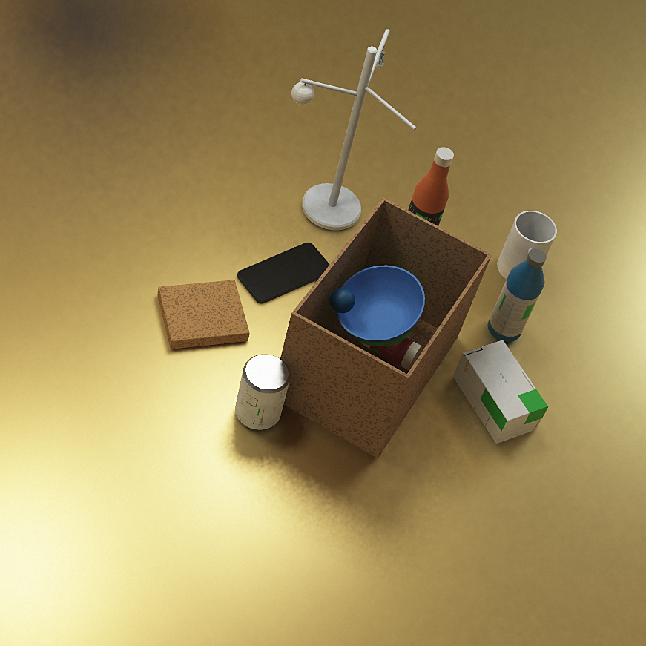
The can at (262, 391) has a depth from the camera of 2.02 m.
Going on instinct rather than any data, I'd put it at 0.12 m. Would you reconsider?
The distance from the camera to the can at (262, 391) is 2.02 m.
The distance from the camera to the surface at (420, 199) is 2.29 m.
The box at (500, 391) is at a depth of 2.15 m.
